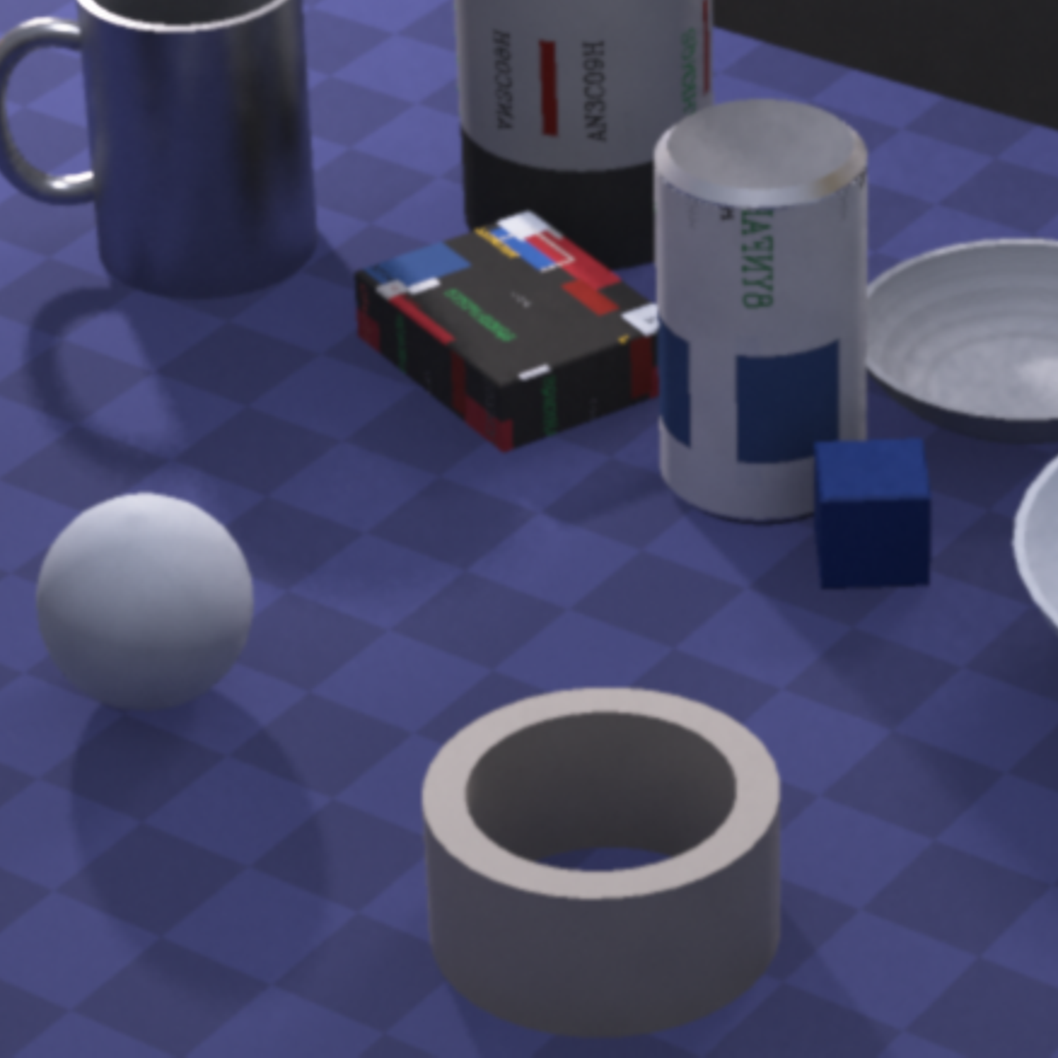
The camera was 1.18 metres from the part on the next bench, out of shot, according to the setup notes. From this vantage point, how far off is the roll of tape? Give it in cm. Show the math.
Real size ≈ 9.8 cm
Endpoints: (426, 863), (779, 863)
Apparent size = 779 - 426 = 353 px
Focal length ≈ 5150 px
Depth = focal length * real size / apparent size = 5150 * 9.8 / 353 = 143.0 cm
